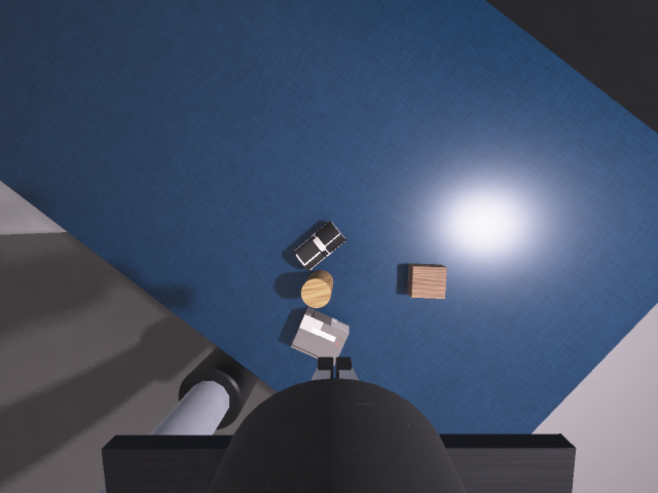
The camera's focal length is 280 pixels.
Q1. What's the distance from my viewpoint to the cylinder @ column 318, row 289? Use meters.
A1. 0.316 m

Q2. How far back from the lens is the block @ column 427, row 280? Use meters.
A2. 0.34 m

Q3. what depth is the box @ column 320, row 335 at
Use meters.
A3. 0.348 m

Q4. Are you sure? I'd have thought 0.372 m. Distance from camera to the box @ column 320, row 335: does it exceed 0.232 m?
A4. Yes

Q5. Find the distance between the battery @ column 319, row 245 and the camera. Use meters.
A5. 0.336 m

